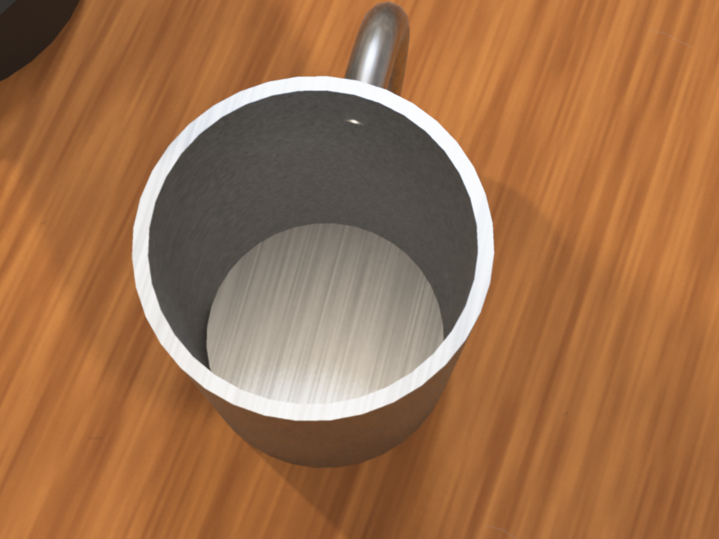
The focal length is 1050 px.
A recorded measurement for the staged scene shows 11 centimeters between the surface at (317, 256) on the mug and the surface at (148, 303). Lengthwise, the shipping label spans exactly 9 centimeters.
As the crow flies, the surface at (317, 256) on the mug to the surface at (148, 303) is 11 centimeters.
